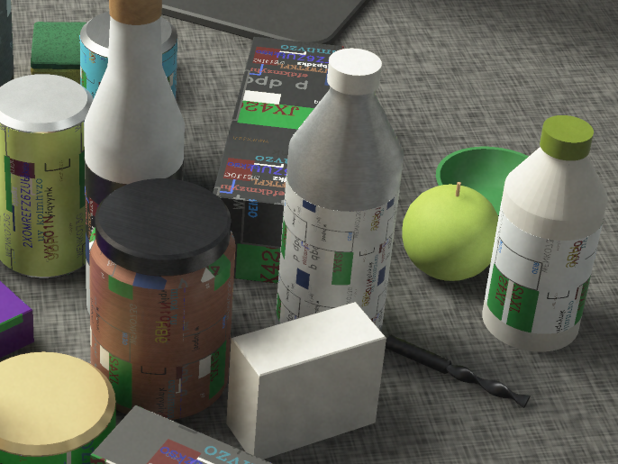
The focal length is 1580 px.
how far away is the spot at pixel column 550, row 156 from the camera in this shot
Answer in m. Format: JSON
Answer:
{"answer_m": 0.946}
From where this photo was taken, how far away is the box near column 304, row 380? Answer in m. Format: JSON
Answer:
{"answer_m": 0.893}
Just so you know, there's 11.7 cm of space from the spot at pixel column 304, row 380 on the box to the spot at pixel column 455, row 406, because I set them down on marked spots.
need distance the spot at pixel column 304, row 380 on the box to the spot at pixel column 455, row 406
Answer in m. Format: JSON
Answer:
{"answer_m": 0.117}
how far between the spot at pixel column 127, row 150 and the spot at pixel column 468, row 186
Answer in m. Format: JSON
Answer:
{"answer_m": 0.319}
